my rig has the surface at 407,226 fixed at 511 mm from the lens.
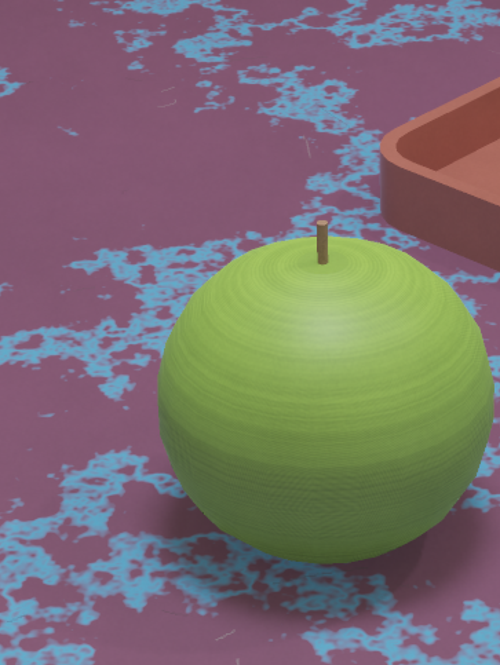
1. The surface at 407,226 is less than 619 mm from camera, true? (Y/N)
Y
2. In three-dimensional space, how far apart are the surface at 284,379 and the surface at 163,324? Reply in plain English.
Straight line: 106 mm.
